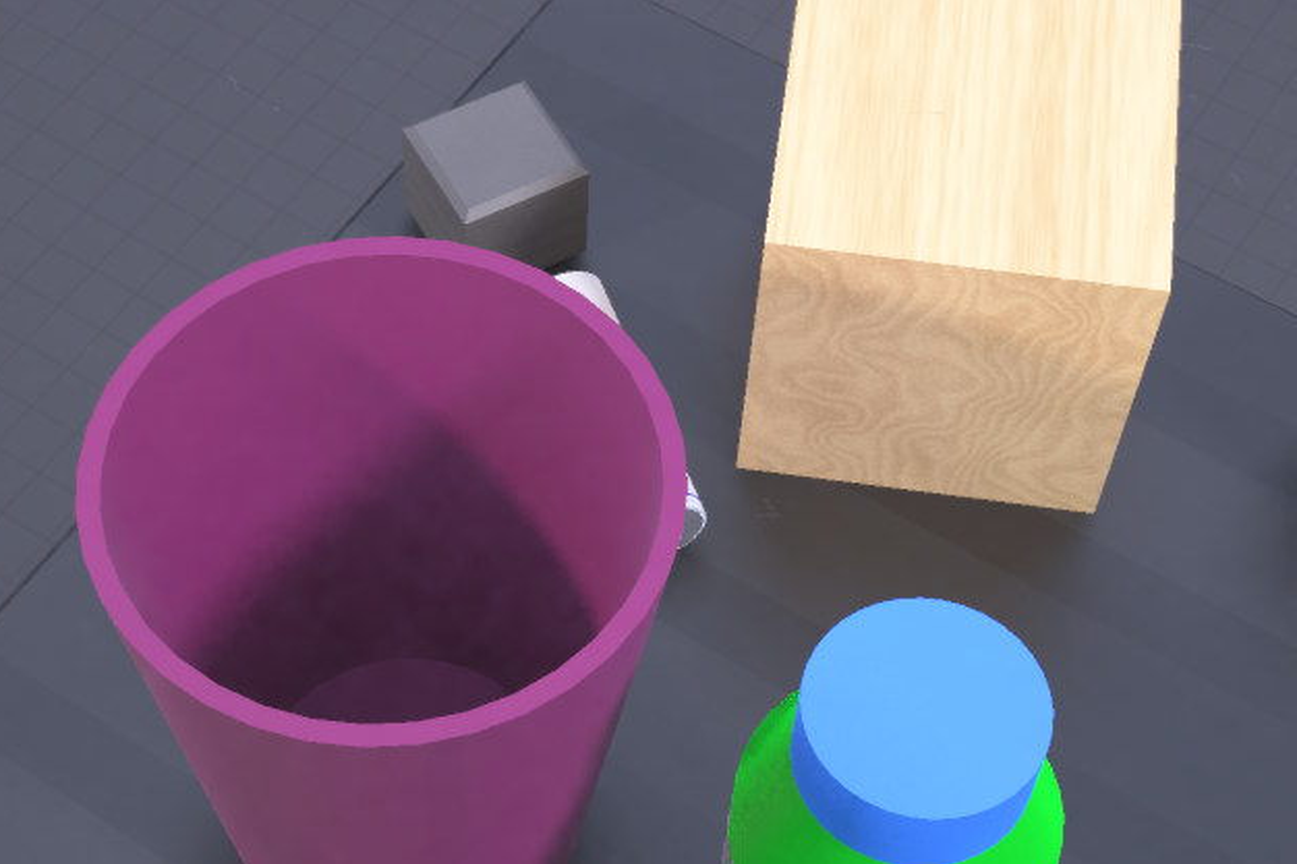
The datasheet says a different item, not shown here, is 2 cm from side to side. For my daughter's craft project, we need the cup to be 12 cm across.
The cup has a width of 7.3 cm.
